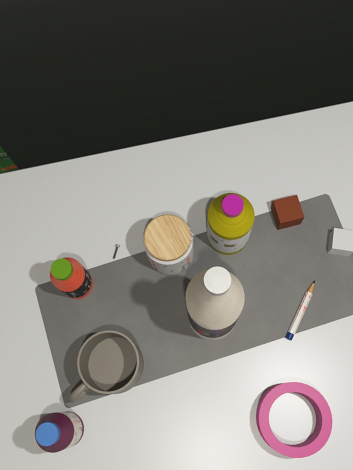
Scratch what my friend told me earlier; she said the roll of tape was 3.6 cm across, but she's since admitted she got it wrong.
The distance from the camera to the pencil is 92 cm.
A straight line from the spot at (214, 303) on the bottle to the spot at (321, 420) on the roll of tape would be 29.1 cm long.
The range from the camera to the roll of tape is 85.1 cm.
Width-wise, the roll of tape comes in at 10.8 cm.
